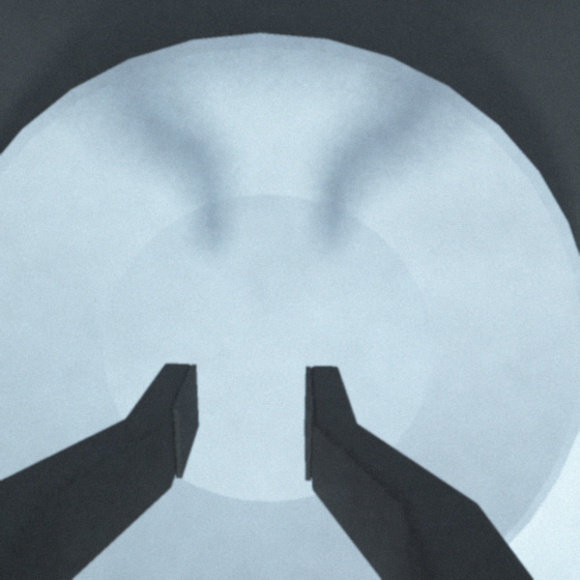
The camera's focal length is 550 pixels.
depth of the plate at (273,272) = 168 mm
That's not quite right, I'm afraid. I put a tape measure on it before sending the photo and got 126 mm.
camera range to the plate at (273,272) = 126 mm
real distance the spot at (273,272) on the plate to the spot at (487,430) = 62 mm
